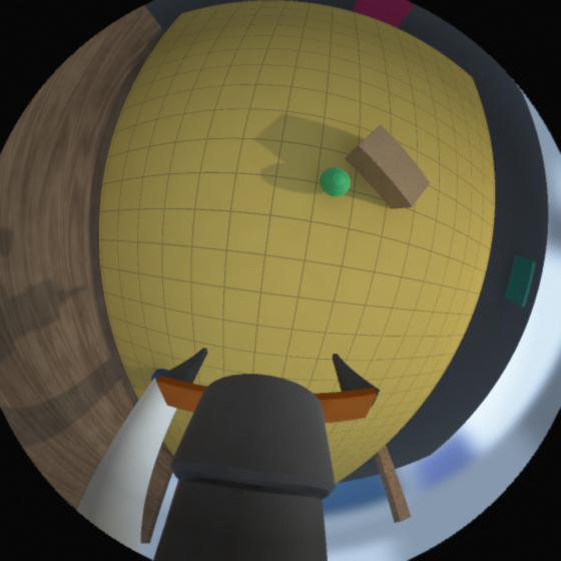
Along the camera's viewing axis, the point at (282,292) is 11 inches out.
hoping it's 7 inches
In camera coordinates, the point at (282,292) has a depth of 11 inches.
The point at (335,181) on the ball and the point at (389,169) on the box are 2.8 inches apart.
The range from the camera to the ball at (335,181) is 7.9 inches.
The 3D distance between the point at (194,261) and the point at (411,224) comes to 13.5 inches.
